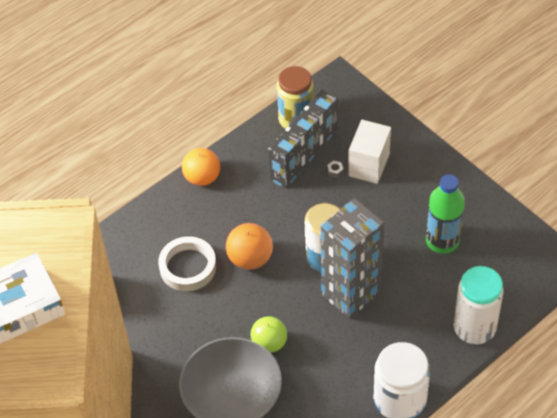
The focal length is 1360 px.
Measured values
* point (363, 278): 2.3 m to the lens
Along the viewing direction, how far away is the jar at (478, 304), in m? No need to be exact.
2.2
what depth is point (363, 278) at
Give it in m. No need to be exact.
2.3
